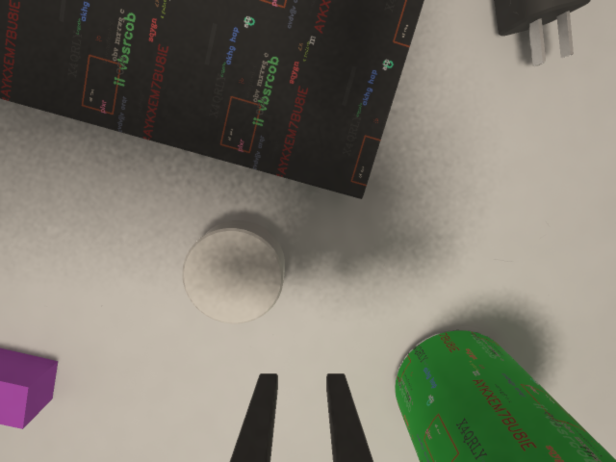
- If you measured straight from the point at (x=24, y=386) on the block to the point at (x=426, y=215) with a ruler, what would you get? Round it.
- About 24 cm apart.
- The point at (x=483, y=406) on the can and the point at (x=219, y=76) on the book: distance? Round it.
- Straight line: 19 cm.
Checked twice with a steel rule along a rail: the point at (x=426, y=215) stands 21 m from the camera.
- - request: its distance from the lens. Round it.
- I think there's been a mix-up: it looks like 21 cm, not 21 m.
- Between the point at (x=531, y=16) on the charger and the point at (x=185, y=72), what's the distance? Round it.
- 15 cm or so.
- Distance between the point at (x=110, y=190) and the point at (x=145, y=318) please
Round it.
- It's about 8 cm.
